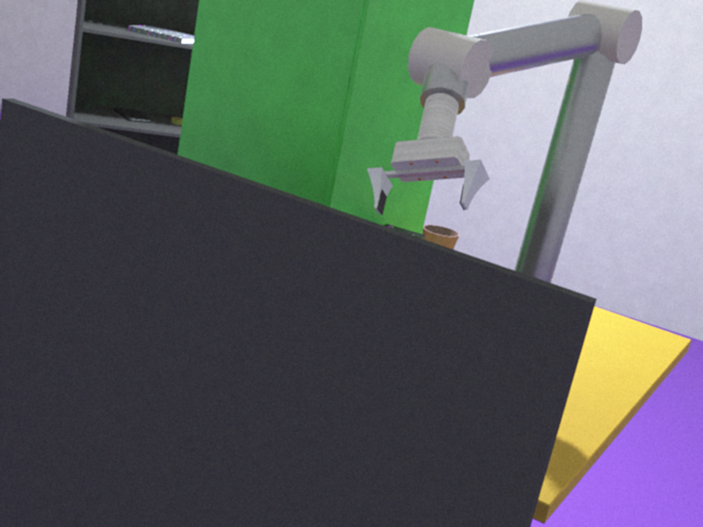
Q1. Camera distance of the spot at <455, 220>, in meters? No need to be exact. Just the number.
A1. 4.9

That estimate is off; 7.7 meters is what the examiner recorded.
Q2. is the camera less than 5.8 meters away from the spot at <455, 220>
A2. nope

